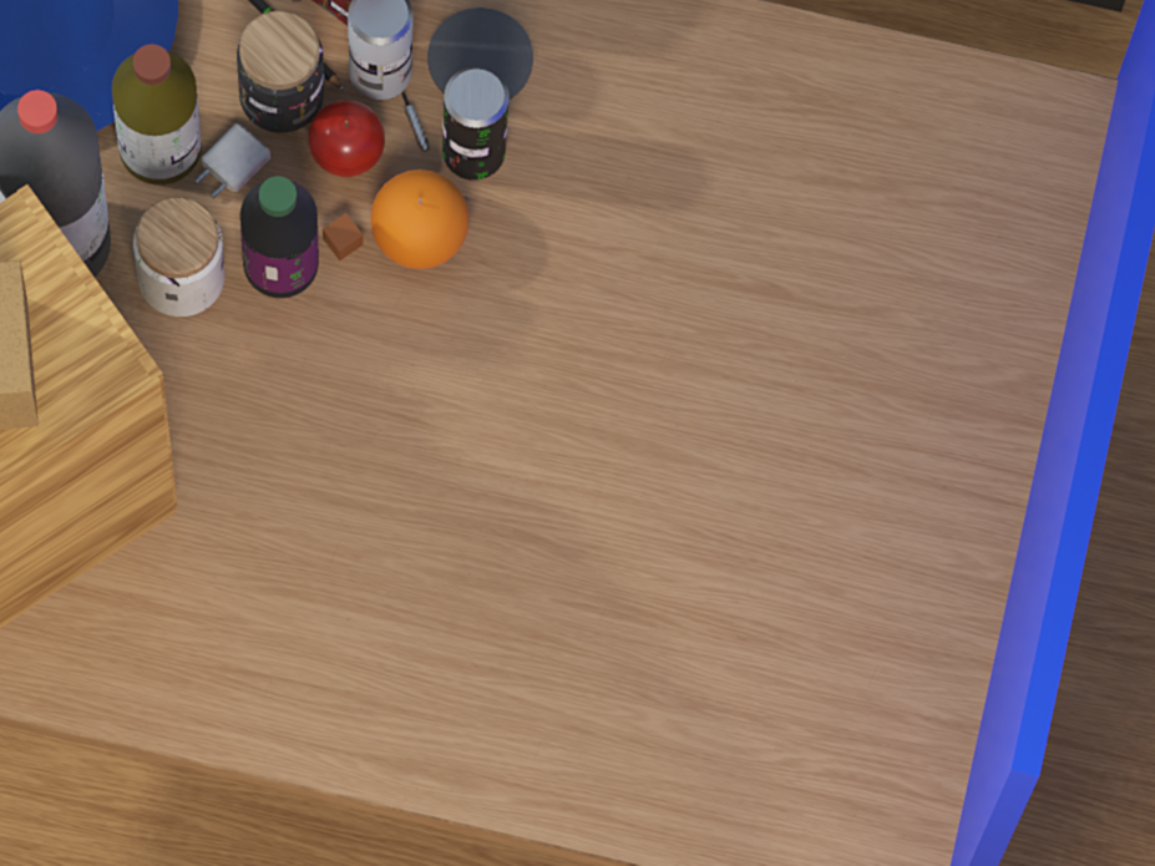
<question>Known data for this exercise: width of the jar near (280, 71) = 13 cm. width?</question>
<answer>13 cm</answer>
